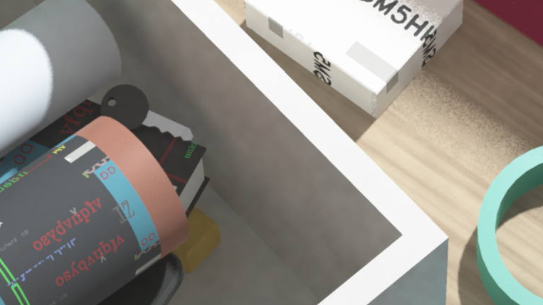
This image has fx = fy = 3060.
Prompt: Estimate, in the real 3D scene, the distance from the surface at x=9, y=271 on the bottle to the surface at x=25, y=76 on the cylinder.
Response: 12 centimeters

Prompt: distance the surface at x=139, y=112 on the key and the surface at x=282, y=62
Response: 13 centimeters

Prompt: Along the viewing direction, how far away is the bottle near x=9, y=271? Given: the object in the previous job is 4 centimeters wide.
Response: 124 centimeters

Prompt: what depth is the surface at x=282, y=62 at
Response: 147 centimeters

